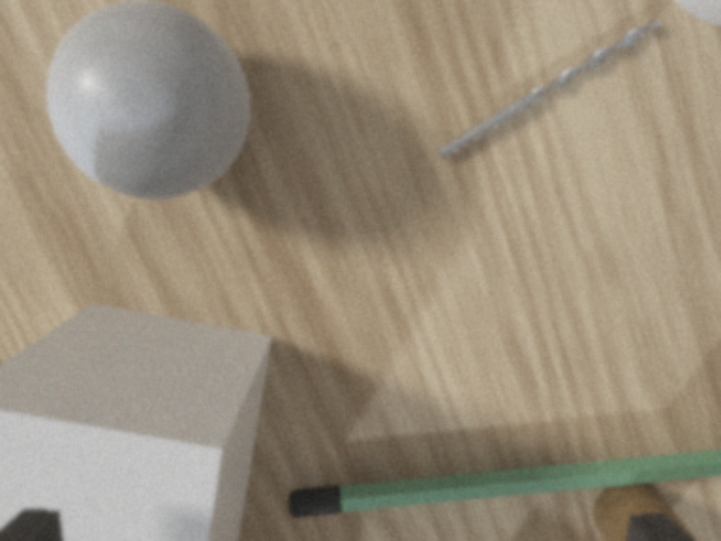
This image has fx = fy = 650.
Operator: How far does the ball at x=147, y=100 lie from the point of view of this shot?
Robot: about 0.117 metres
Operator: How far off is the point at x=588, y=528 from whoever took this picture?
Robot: about 0.18 metres
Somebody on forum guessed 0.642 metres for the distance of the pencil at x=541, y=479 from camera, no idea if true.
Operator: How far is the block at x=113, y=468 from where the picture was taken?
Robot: about 0.112 metres
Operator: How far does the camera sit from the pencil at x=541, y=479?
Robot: about 0.169 metres
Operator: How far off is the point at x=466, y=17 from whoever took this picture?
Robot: about 0.15 metres
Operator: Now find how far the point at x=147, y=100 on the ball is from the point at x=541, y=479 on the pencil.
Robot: about 0.131 metres
